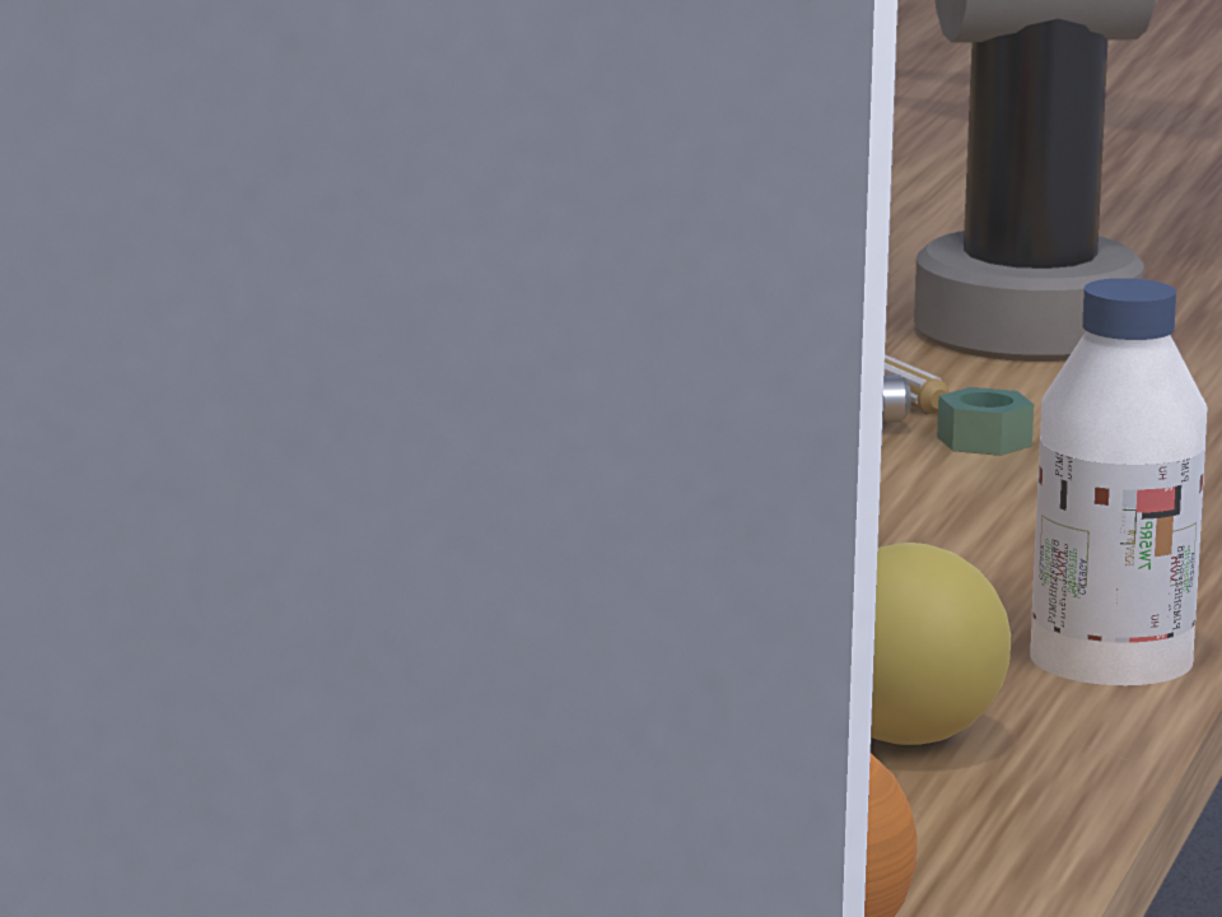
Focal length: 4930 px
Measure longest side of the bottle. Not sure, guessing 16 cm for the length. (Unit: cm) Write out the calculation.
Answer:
Distance from the camera ≈ 162.2 cm
Endpoints: (1111, 684), (1130, 277)
Apparent span = √((1130 − 1111)² + (684 − 277)²) = 407 px
Real span = distance from the camera × apparent span ÷ focal length = 162.2 × 407 ÷ 4930 = 13.4 cm
